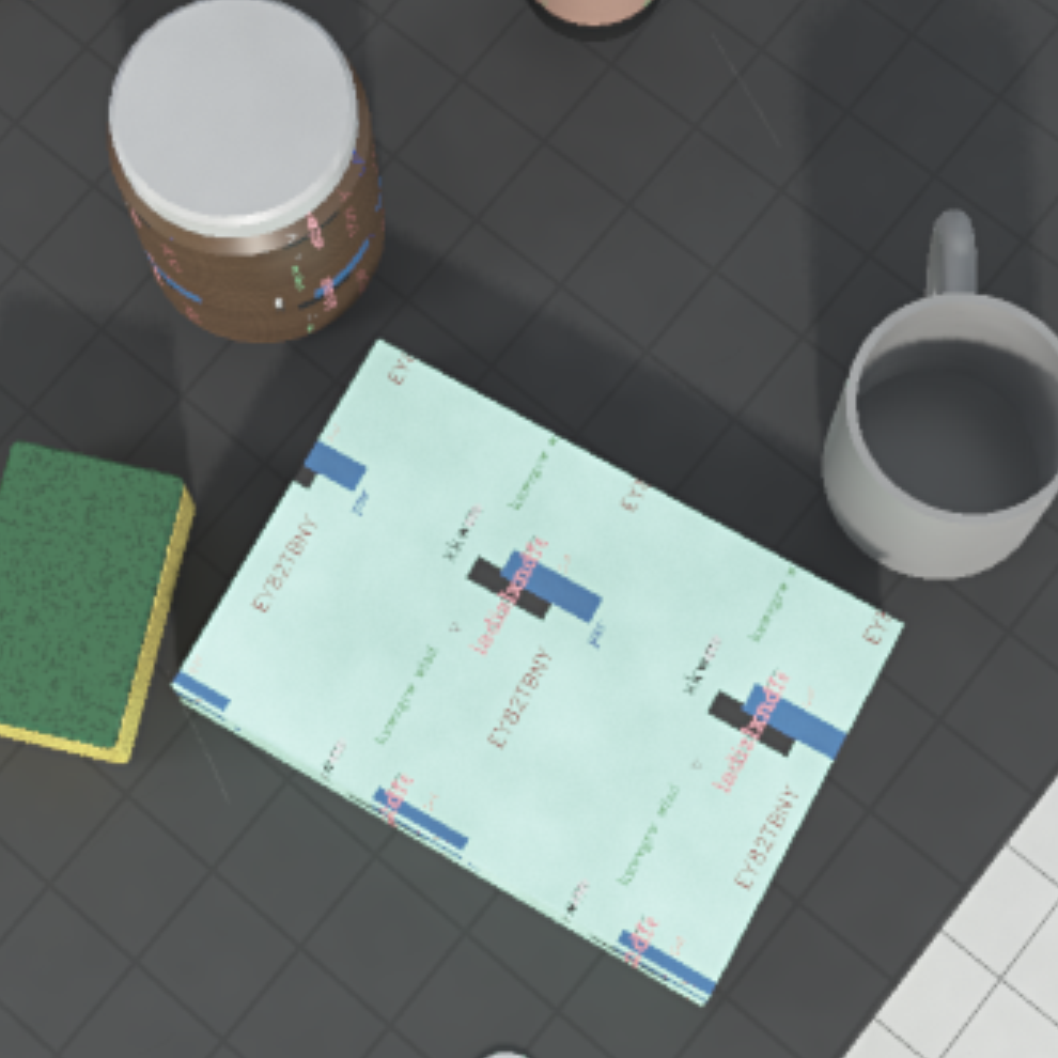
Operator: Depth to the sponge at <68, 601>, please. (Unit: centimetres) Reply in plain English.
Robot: Estimated at 89.5 cm.
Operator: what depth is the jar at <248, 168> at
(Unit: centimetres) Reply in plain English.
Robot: About 85.3 cm from the camera.
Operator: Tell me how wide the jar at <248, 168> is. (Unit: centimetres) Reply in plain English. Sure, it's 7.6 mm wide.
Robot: 7.6 mm can't be right. It looks like about 7.6 cm.
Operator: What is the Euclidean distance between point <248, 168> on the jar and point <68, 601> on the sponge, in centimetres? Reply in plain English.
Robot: They're about 15.1 cm apart.
